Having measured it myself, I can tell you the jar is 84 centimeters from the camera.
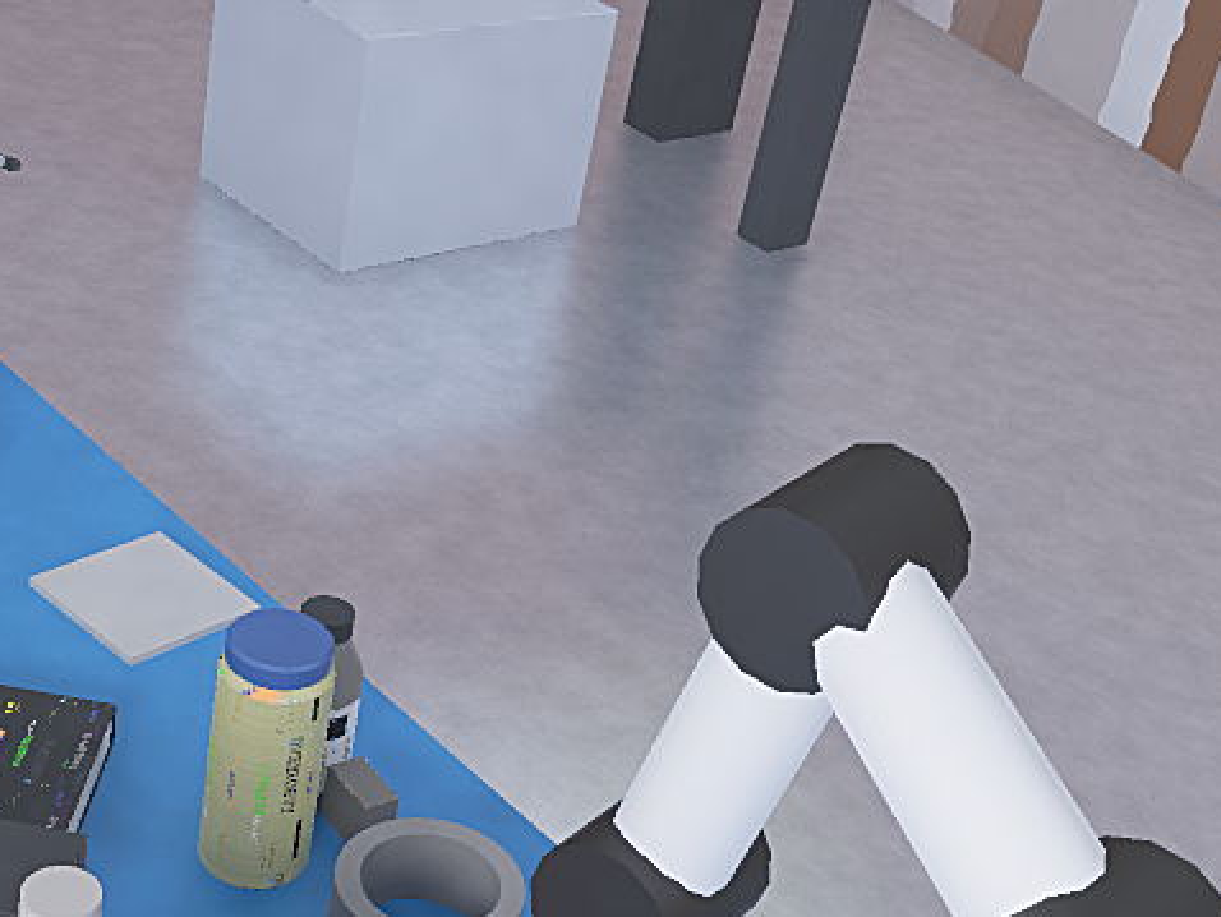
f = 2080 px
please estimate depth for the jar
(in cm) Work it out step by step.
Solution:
Depth ≈ 84.0 cm (your figure)
There's nothing to calculate: the depth is 84.0 cm.
